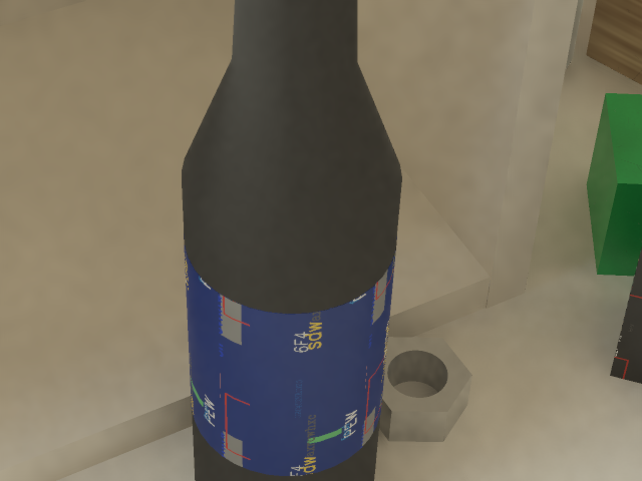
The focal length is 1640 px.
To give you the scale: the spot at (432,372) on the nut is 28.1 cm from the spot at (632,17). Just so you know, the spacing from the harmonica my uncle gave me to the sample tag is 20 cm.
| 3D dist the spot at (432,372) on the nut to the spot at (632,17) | 28.1 cm. |
